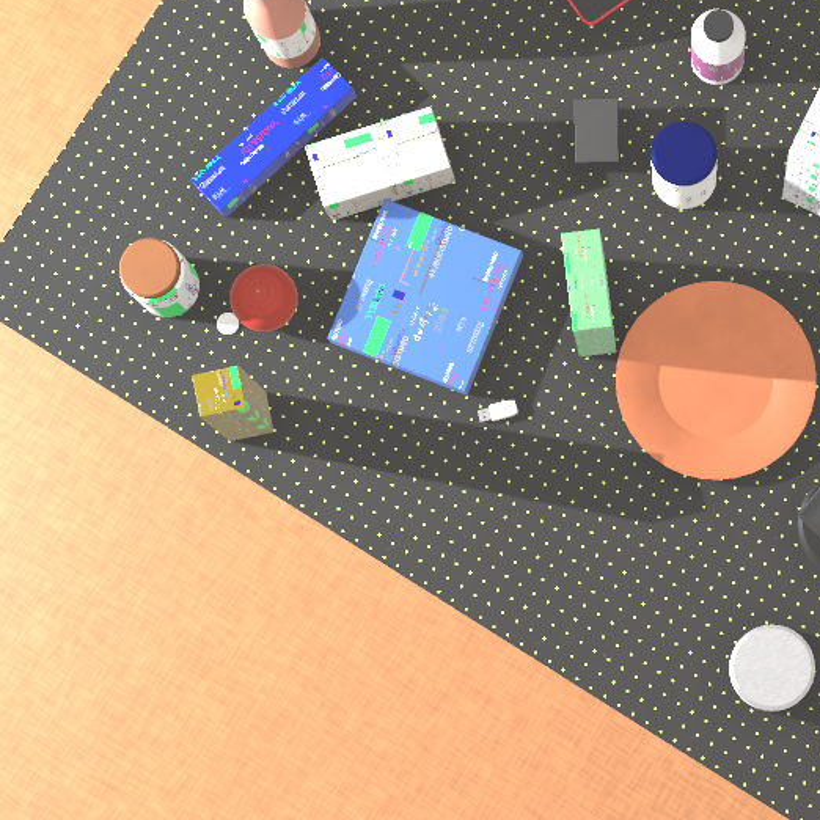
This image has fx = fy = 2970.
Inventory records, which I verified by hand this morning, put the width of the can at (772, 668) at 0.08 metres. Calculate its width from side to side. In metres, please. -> Edge to edge, the can at (772, 668) spans 0.08 metres.
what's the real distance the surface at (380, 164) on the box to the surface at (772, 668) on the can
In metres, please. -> A straight line from the surface at (380, 164) on the box to the surface at (772, 668) on the can would be 0.61 metres long.
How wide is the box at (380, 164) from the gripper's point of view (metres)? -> Measured across, the box at (380, 164) comes to 0.07 metres.
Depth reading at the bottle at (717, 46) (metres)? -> The distance from the camera to the bottle at (717, 46) is 2.82 metres.
